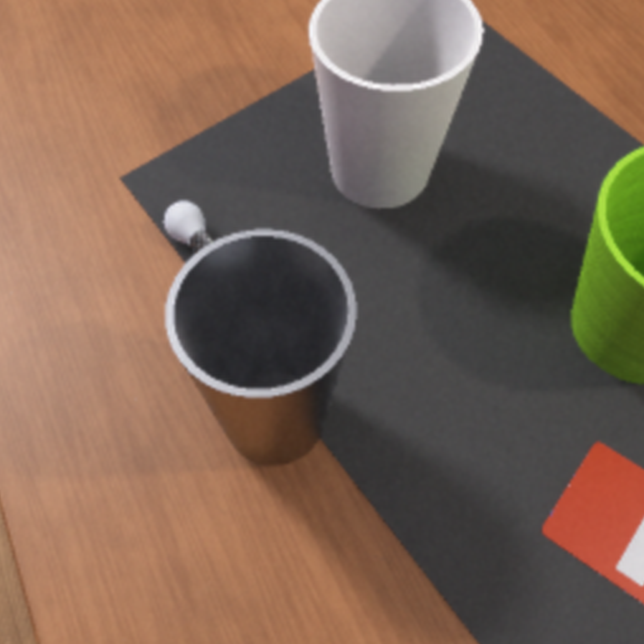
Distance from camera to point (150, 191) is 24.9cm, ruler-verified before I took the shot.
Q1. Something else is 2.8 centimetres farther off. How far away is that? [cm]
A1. 27.7 centimetres

